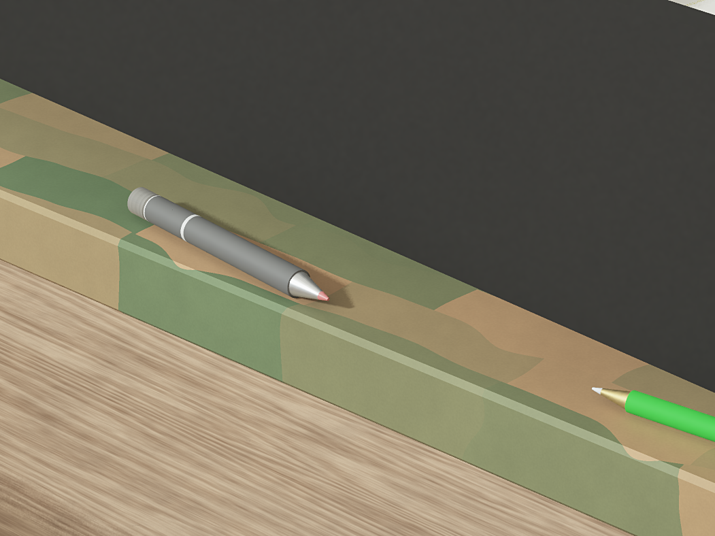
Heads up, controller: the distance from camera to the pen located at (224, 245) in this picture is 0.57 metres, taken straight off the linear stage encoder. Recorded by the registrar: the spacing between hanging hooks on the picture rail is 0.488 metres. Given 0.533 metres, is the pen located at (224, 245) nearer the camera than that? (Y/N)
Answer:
N
